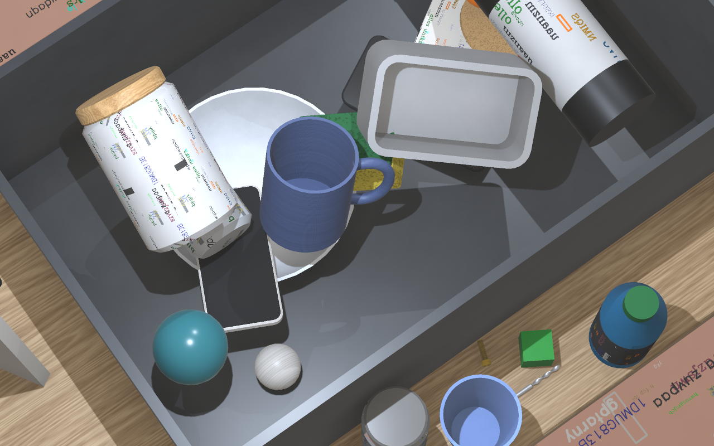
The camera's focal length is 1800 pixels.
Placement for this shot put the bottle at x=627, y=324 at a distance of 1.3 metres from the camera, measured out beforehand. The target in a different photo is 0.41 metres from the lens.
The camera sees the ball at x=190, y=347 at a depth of 1.28 metres.
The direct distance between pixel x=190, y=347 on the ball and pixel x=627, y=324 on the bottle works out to 0.31 metres.
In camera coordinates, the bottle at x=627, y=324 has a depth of 1.3 metres.
